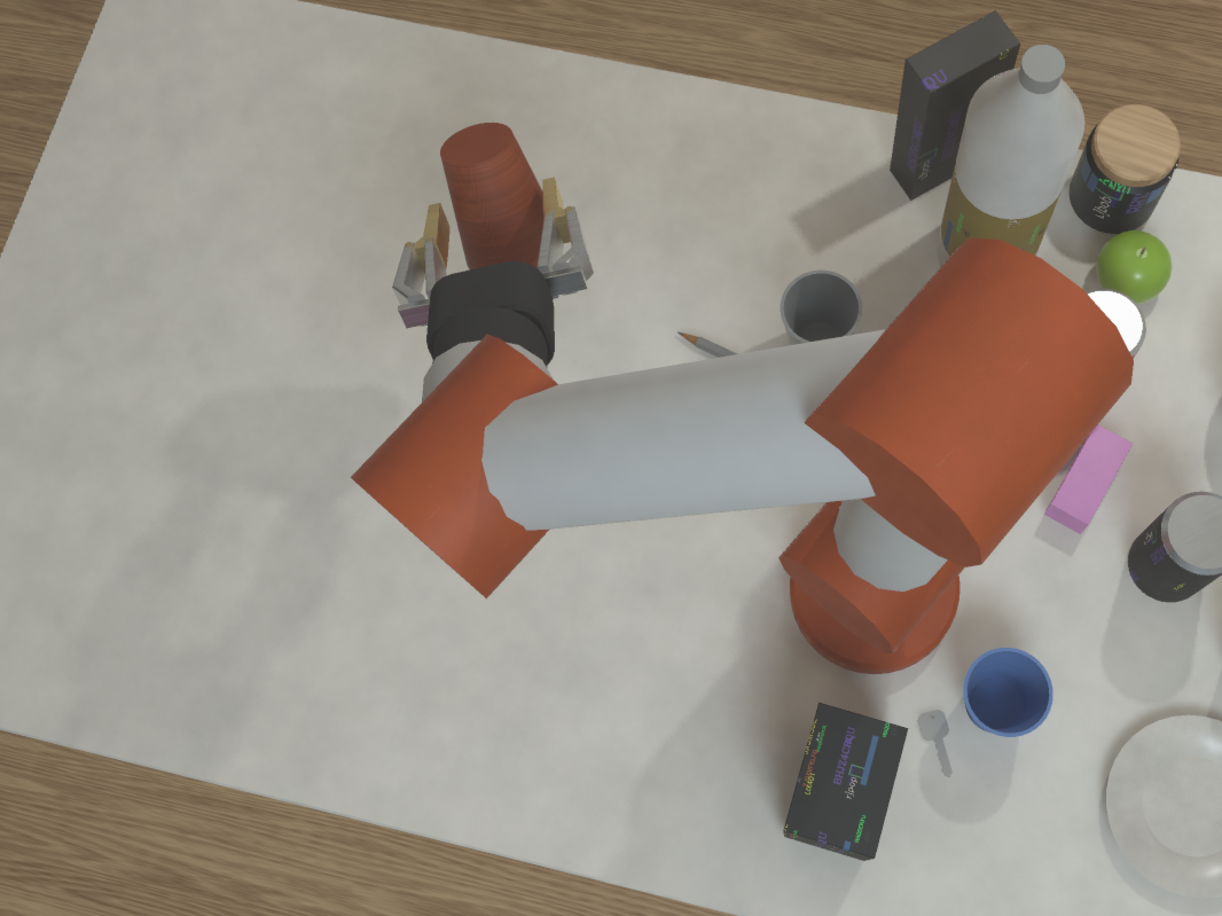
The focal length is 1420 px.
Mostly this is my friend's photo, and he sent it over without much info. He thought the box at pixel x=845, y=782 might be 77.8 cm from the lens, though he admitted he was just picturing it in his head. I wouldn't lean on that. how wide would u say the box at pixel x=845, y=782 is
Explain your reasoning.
Depth ~ 100.8 cm
Edge pixels: (801, 770), (890, 795)
Size in pixels = sqrt((890 - 801)**2 + (795 - 770)**2) = 92 px
Actual size = depth * size in pixels / focal length = 100.8 * 92 / 1420 = 6.5 cm
